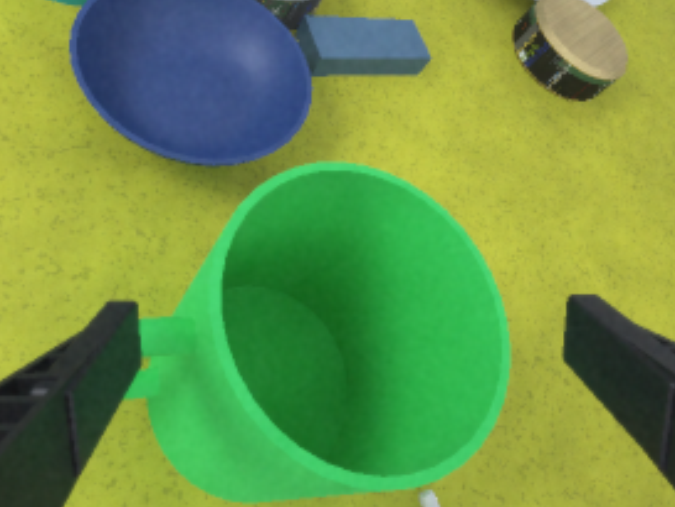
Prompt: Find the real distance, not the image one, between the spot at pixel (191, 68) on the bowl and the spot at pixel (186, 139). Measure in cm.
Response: About 4.7 centimeters.

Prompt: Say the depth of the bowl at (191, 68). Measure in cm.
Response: About 29.6 centimeters.

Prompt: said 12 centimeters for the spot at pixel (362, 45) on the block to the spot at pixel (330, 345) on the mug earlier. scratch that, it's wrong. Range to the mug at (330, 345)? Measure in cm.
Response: About 26.9 centimeters.

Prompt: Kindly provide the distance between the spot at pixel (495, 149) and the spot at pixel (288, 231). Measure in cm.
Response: About 21.8 centimeters.

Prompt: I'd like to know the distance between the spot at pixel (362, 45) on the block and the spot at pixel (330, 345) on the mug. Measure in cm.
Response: About 18.6 centimeters.

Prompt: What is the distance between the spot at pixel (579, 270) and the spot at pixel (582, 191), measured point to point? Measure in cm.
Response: About 6.5 centimeters.

